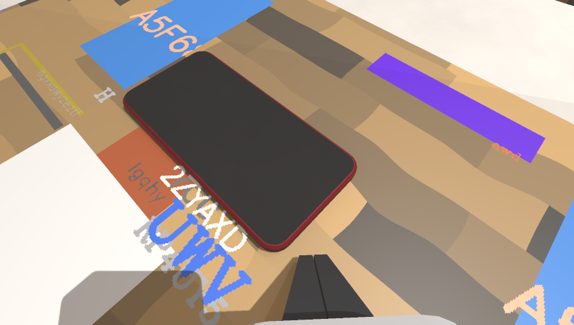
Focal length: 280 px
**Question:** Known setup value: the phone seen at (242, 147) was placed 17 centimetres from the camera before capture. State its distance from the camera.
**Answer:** 17 centimetres

